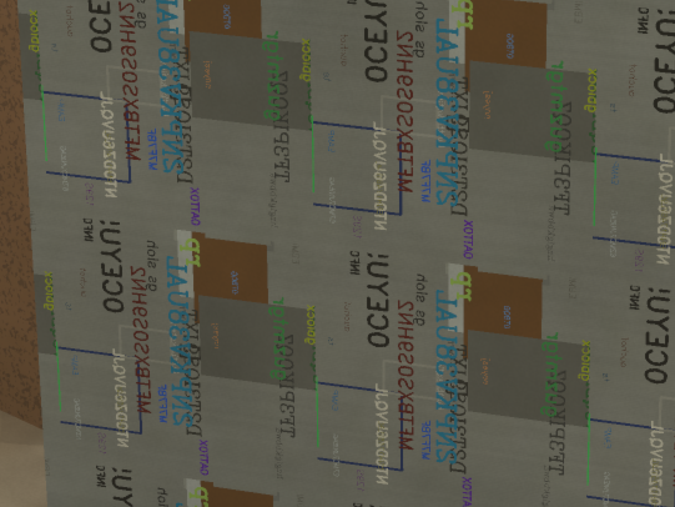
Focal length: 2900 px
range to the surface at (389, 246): 79 cm
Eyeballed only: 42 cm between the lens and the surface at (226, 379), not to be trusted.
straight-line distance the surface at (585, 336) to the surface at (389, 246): 6 cm
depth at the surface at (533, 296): 78 cm
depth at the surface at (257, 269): 81 cm
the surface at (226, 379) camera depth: 82 cm
